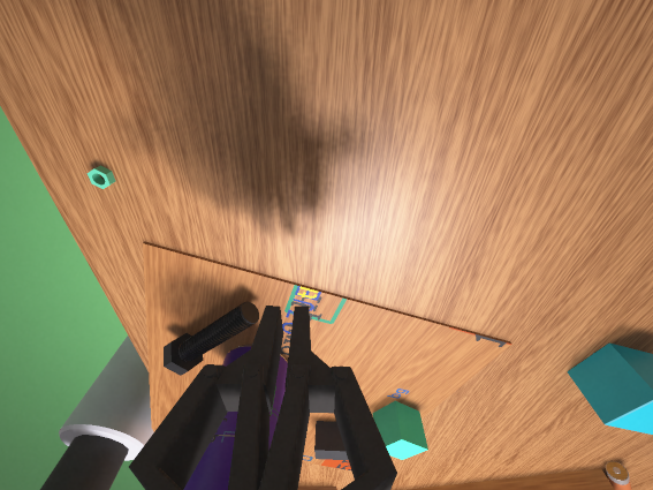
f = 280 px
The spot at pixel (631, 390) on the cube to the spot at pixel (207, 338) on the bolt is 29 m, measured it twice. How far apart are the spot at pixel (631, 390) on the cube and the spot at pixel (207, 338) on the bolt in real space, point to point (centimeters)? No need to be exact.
It looks closer to 29 cm, so I'd double-check that 29 m.

